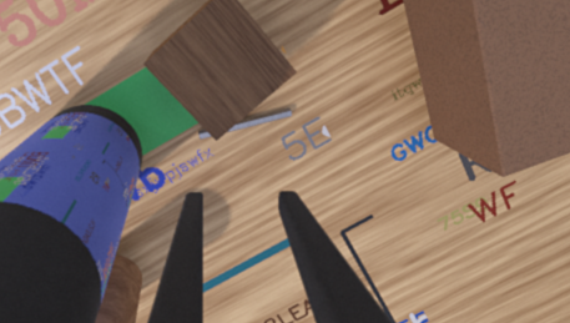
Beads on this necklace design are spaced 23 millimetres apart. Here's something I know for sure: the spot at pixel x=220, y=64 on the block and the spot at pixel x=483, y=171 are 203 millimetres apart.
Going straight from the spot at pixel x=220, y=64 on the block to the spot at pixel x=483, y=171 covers 203 millimetres.
